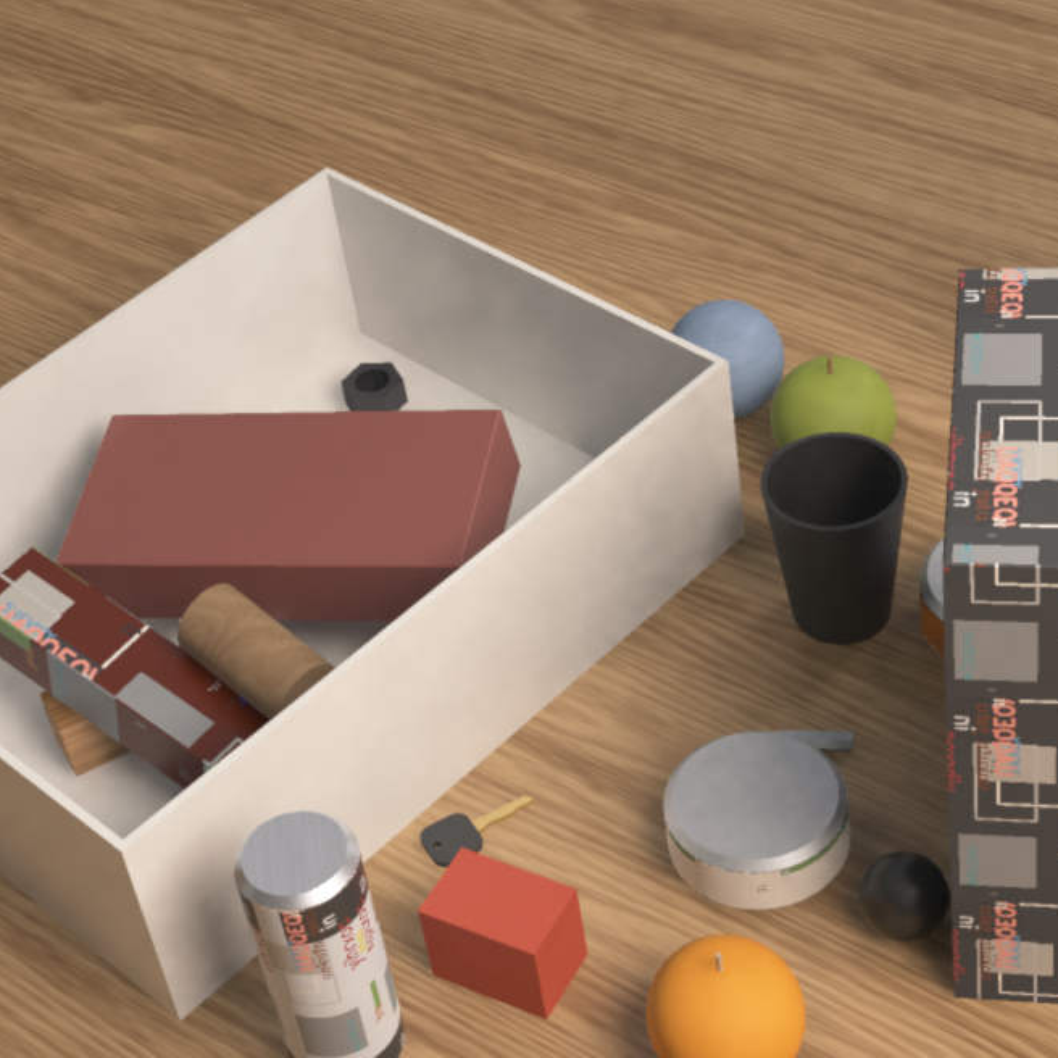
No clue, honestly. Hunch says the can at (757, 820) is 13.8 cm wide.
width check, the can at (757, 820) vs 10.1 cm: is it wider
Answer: No.
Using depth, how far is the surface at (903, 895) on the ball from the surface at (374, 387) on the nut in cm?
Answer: 49.5 cm.
